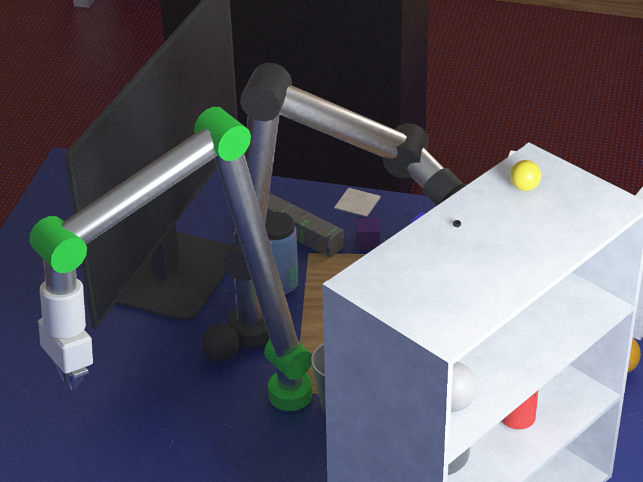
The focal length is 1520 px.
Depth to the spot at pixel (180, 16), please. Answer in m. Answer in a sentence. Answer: Along the camera's viewing axis, the spot at pixel (180, 16) is 3.92 meters out.
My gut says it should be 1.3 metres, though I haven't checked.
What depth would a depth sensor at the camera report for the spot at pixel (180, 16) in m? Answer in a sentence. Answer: Along the camera's viewing axis, the spot at pixel (180, 16) is 3.92 meters out.
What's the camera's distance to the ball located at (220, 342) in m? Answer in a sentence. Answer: Relative to the camera, the ball located at (220, 342) sits at a depth of 2.59 meters.
